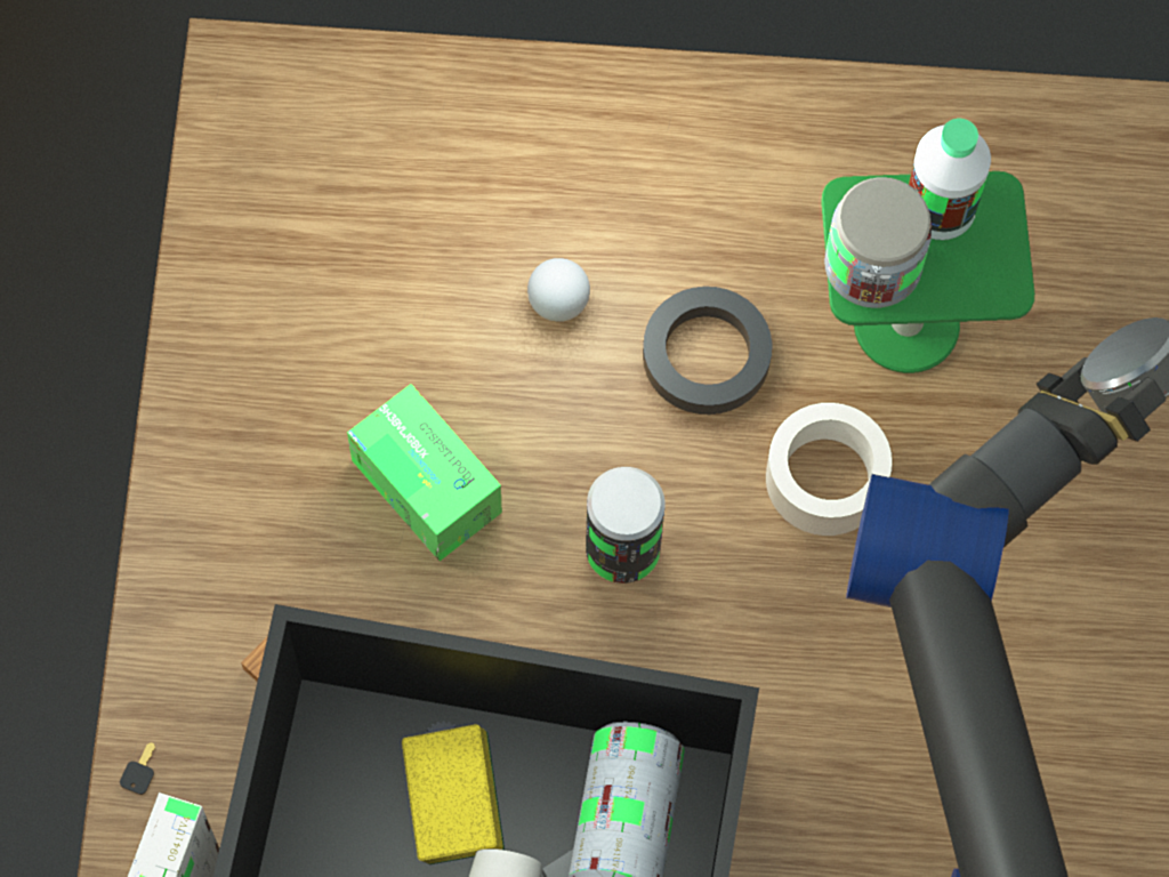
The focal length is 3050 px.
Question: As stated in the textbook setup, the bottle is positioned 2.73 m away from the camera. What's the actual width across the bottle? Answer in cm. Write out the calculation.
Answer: Distance from the camera = 273.0 cm (given)
Opposite edges: (912, 168), (982, 188)
Span in pixels = sqrt((982 - 912)^2 + (188 - 168)^2) = 73 px
Actual span = distance from the camera * span in pixels / focal length = 273.0 * 73 / 3050 = 6.5 cm
